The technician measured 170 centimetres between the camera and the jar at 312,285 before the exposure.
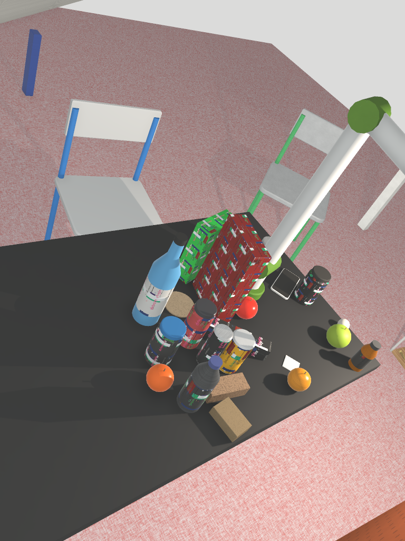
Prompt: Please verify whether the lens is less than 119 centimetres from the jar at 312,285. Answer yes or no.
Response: no

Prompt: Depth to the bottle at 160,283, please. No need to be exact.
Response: 130 centimetres.

